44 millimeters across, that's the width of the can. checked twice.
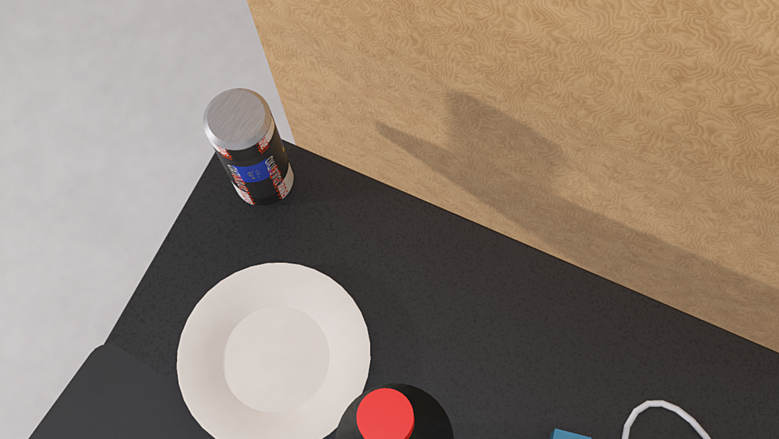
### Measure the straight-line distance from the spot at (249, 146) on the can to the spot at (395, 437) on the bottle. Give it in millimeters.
276 millimeters

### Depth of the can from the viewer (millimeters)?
654 millimeters

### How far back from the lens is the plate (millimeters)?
716 millimeters

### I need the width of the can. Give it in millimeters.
44 millimeters

